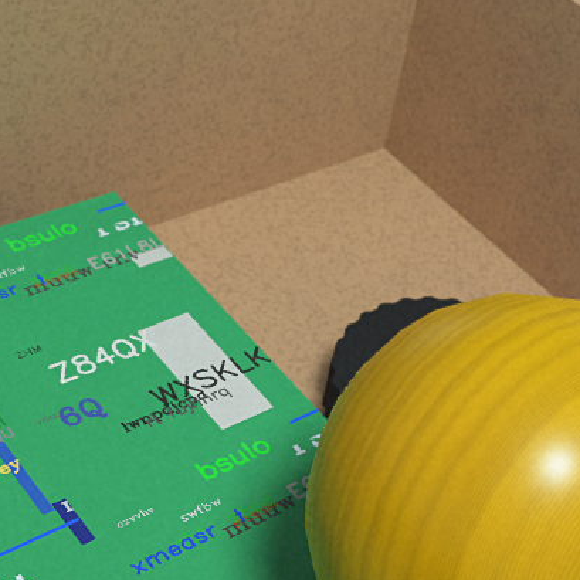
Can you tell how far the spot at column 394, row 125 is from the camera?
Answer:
about 363 millimetres
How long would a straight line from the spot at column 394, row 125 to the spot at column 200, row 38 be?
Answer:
about 78 millimetres
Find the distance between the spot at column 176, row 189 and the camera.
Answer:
about 329 millimetres
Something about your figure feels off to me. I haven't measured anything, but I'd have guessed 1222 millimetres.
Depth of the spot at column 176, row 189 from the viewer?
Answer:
about 329 millimetres
